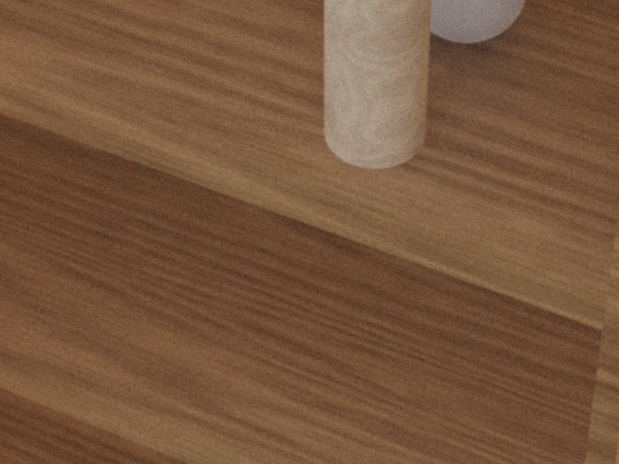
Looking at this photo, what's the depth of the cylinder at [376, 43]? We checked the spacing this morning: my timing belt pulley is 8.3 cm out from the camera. Close to 60.4 cm.
